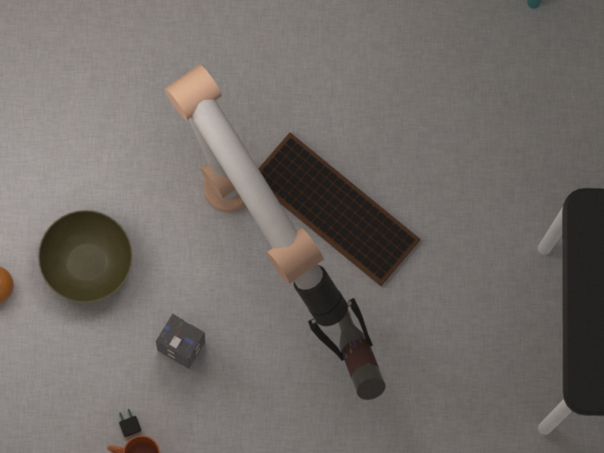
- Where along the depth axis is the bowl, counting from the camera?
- It's about 5.31 metres away.
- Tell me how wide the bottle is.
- Roughly 0.06 metres.
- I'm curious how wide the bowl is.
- Just about 0.19 metres.
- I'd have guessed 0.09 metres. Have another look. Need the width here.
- About 0.19 metres.
